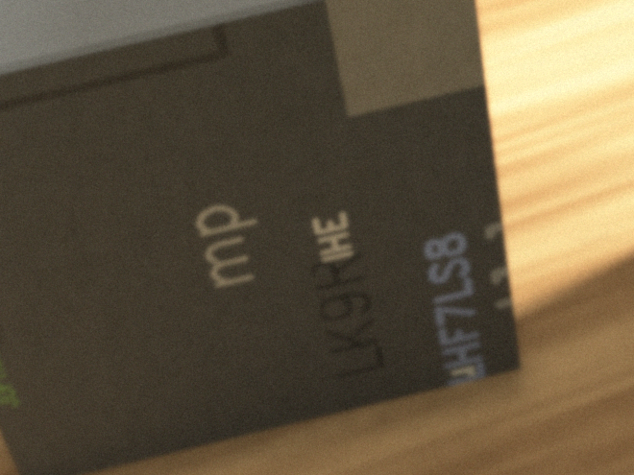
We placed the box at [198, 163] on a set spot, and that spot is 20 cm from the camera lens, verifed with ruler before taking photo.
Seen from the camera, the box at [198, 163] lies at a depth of 20 cm.
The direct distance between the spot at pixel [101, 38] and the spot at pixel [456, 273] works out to 6 cm.
